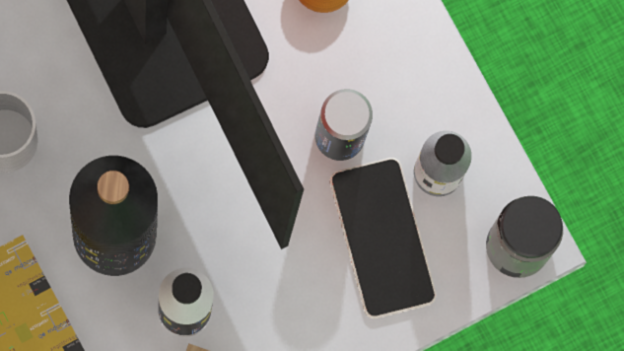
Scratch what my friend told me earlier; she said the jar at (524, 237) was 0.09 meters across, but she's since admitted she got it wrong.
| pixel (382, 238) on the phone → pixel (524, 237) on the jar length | 0.19 meters |
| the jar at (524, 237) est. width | 0.07 meters |
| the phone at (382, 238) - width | 0.08 meters |
